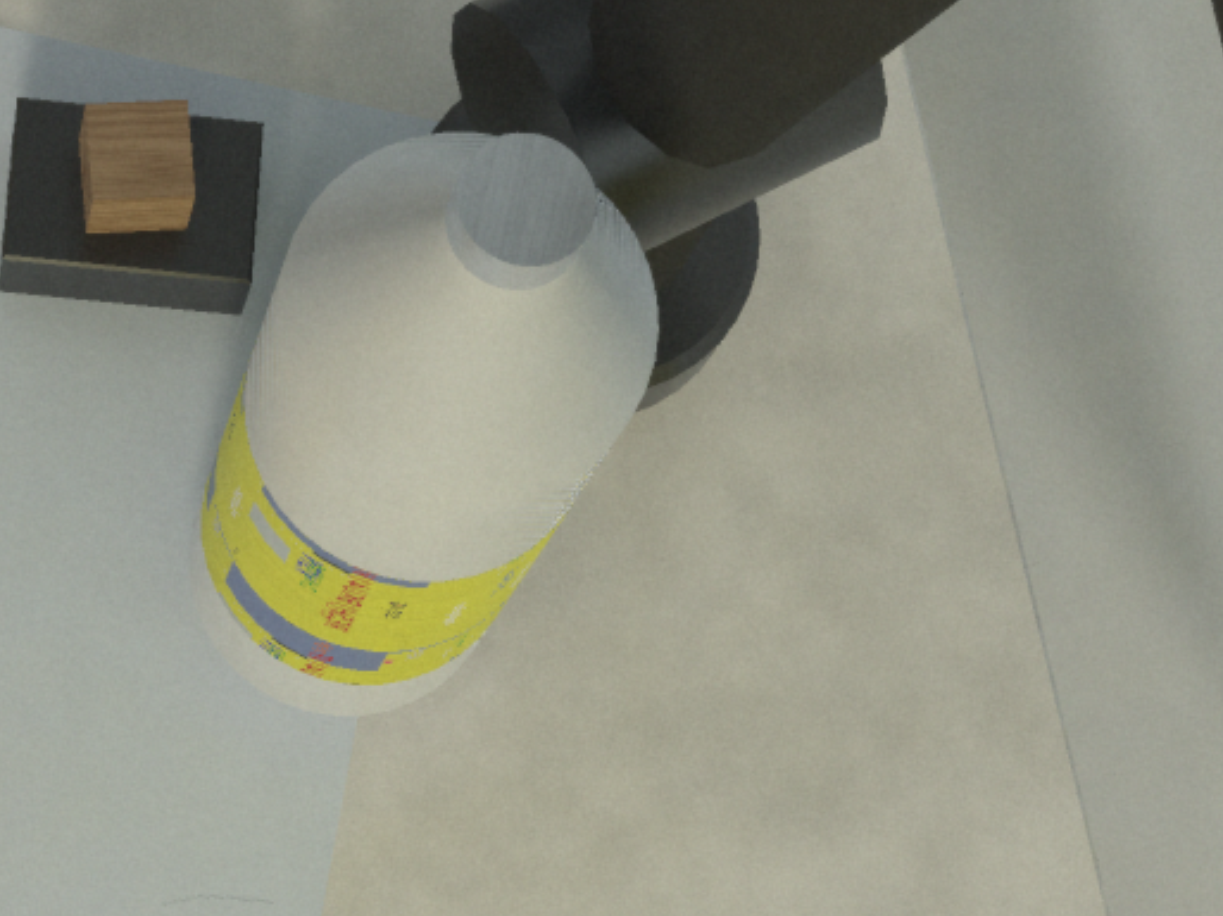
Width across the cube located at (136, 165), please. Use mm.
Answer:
30
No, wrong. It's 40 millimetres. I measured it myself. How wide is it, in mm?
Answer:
40
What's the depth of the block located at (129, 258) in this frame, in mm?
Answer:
1514
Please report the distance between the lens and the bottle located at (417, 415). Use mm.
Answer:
1200
